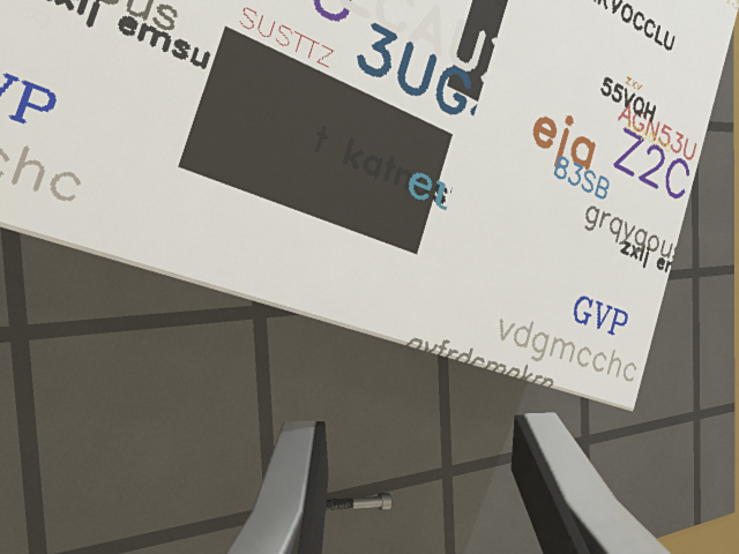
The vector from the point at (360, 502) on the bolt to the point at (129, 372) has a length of 7.3 centimetres.
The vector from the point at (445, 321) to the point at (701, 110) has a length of 9.5 centimetres.
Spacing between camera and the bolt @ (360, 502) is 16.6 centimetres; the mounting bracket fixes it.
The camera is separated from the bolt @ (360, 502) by 16.6 centimetres.
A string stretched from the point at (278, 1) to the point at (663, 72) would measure 10.6 centimetres.
